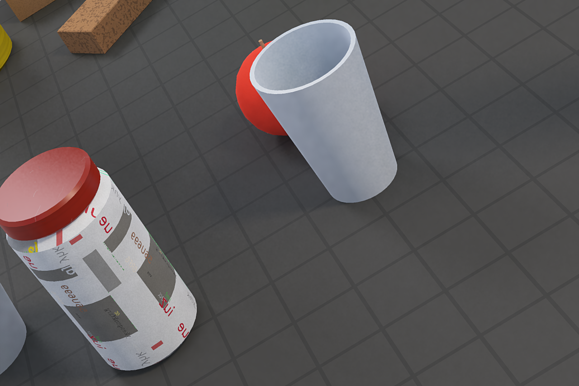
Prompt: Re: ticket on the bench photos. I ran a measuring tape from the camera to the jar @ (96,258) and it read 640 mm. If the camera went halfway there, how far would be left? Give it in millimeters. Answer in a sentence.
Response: It works out to 320 mm.

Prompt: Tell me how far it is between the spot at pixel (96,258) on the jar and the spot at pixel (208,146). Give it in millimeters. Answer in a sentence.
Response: I get 241 mm.

